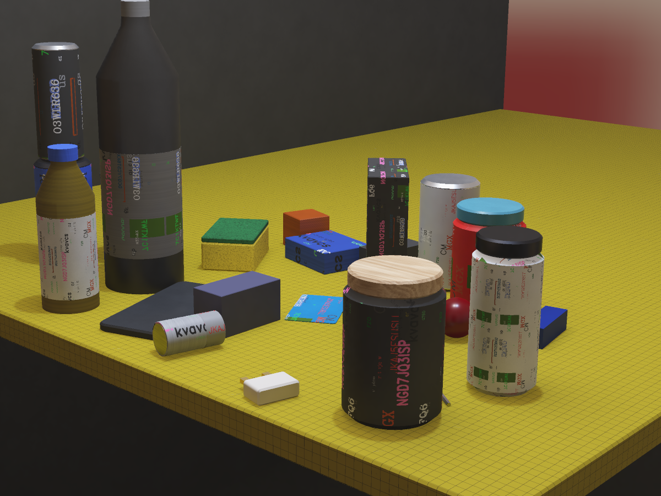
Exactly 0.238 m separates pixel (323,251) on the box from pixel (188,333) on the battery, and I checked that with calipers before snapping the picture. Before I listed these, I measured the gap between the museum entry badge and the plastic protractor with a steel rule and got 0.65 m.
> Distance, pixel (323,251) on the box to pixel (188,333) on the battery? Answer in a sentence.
The stated value is 0.238 m.
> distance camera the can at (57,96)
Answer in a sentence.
That's 1.017 m.
